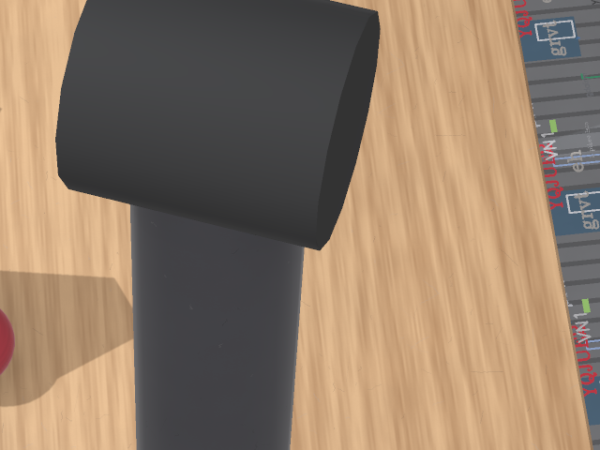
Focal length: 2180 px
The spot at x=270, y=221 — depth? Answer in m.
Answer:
Approx. 0.83 m.
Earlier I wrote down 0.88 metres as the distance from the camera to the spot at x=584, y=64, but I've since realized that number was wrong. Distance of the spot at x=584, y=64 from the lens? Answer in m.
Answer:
Approx. 2.424 m.
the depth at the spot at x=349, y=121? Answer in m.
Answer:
Approx. 0.845 m.
